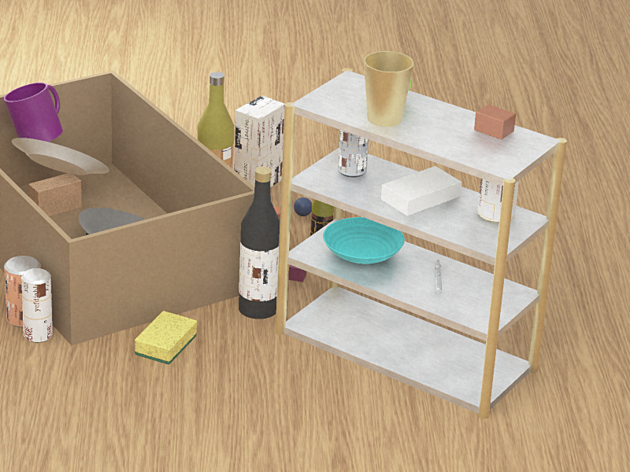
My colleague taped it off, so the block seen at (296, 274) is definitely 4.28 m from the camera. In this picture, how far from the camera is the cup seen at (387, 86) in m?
3.71

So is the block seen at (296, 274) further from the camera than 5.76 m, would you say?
No.

